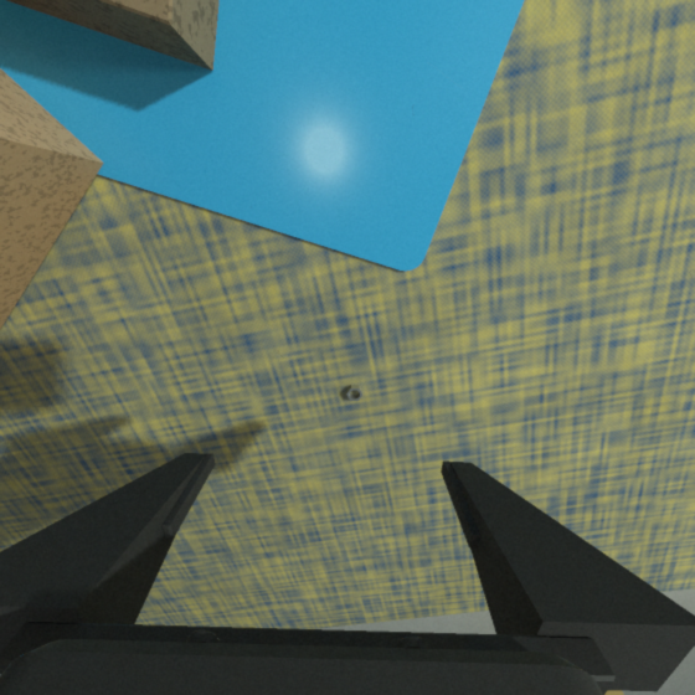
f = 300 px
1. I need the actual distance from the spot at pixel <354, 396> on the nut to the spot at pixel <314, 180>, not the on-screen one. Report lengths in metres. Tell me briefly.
About 0.132 m.
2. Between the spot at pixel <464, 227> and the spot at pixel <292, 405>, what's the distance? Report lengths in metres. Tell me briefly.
Approximately 0.155 m.
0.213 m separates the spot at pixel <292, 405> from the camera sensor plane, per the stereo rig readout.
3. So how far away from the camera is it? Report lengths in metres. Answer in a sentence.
That's given as 0.213 m.
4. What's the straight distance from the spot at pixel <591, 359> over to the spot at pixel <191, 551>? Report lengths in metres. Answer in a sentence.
It comes to 0.354 m.
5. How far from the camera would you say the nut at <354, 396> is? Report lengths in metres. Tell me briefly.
Depth: 0.207 m.
